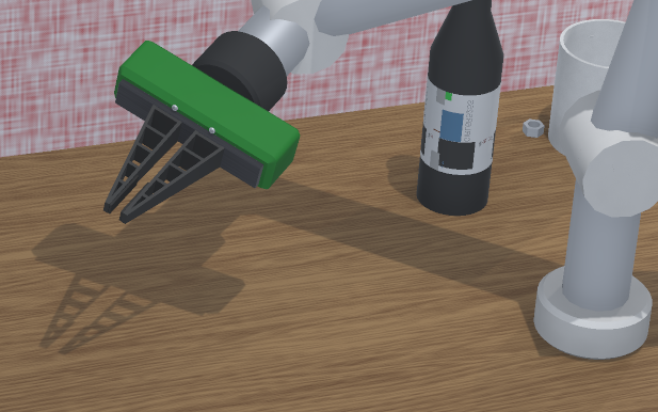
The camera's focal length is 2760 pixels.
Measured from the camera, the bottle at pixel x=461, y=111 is 2.2m away.
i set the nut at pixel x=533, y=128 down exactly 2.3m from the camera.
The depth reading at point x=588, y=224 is 2m.
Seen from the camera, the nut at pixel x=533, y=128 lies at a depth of 2.3m.
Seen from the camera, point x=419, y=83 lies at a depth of 2.7m.
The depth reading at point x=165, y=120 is 2m.
